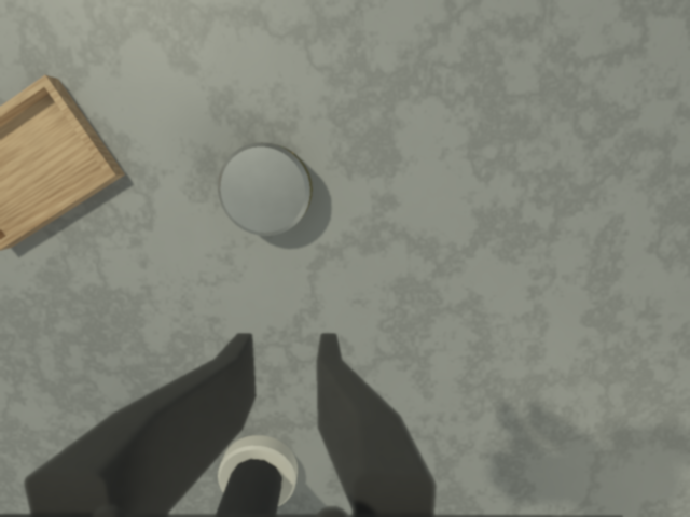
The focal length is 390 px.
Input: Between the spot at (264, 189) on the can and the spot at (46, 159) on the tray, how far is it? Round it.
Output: roughly 22 centimeters
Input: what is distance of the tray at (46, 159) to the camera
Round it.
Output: roughly 38 centimeters
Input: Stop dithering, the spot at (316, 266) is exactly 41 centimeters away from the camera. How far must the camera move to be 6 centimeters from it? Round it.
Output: 35 centimeters
